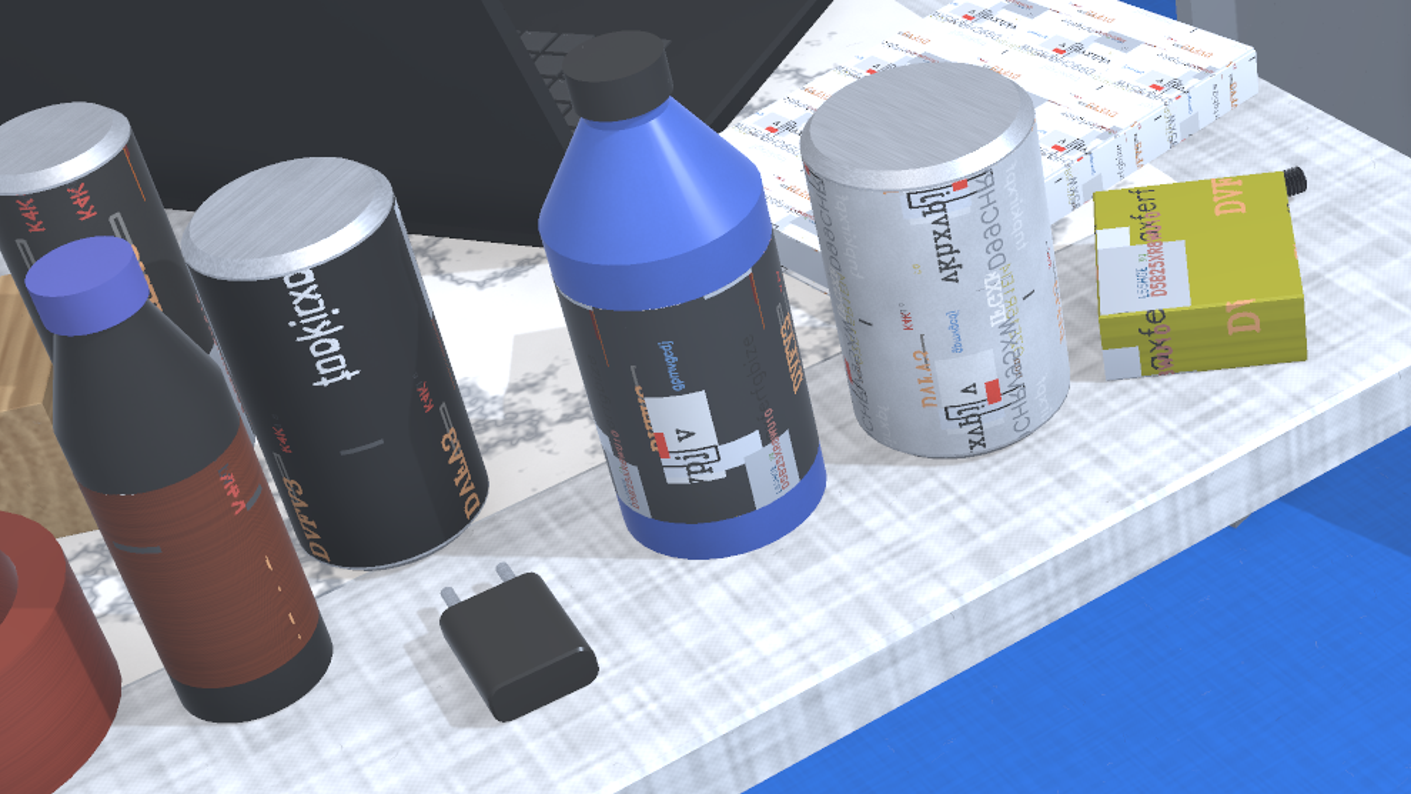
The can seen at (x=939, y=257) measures 72 mm across.
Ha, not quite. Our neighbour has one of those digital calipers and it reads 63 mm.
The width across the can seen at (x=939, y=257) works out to 63 mm.
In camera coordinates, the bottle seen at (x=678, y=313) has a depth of 612 mm.
